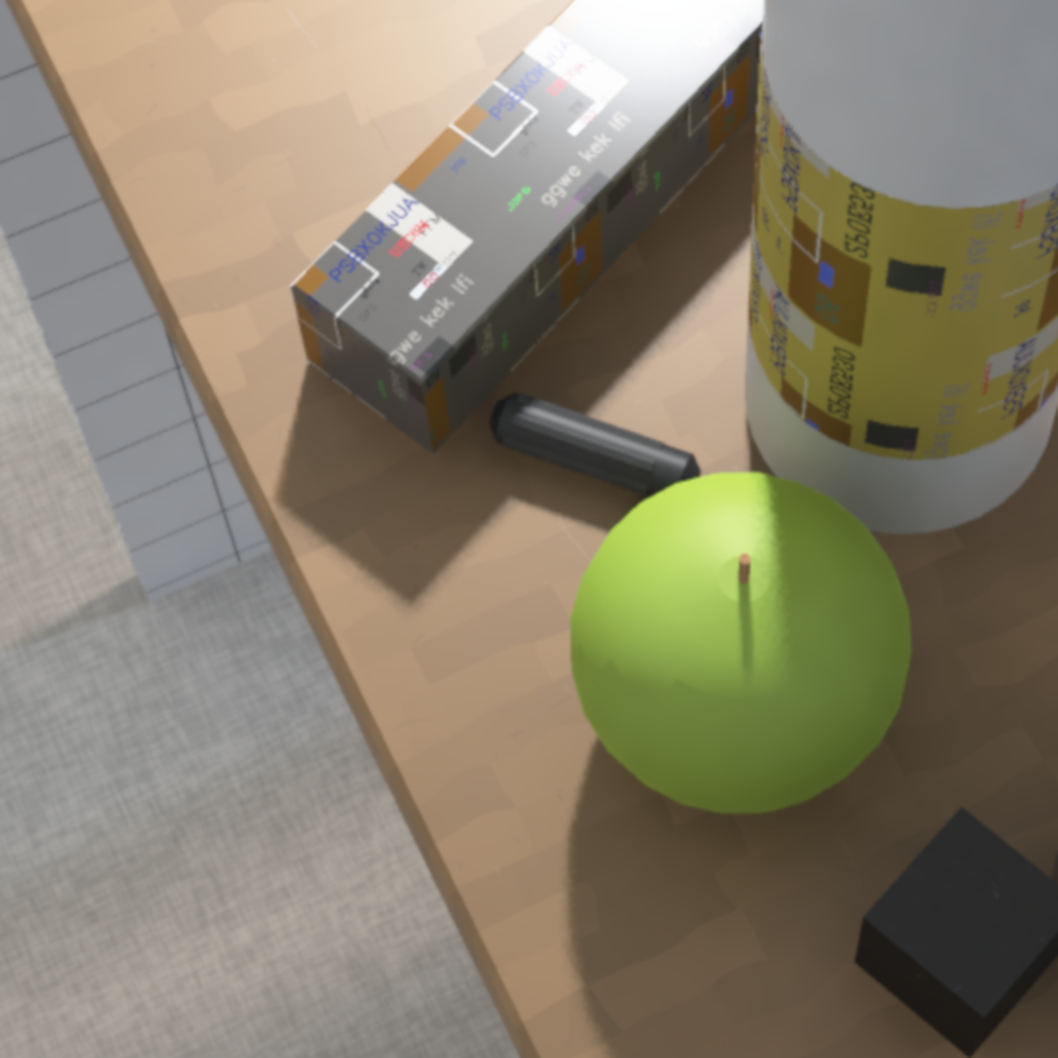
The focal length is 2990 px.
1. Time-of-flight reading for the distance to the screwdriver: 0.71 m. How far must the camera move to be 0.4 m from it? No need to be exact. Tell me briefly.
Going by the figure you gave, it's 0.31 m.
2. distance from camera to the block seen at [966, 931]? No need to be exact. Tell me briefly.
The distance between the lens and the block seen at [966, 931] is 0.64 m.
